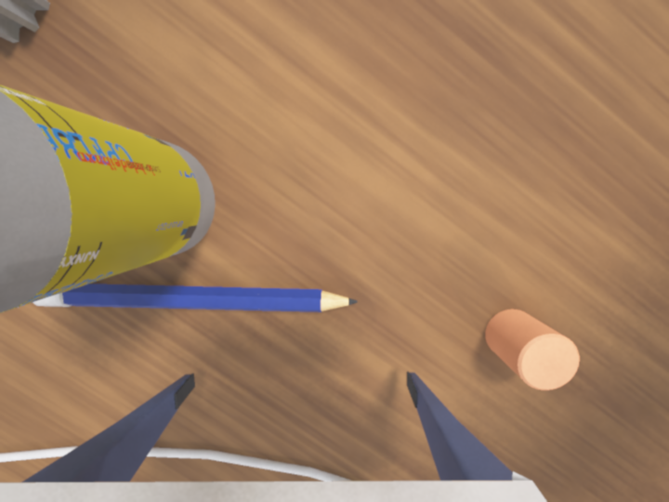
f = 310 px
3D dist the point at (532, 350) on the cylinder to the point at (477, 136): 9 cm
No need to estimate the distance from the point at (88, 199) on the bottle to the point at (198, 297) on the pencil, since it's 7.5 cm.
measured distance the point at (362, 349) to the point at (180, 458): 11.3 cm
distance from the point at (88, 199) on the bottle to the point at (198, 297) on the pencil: 7.5 cm
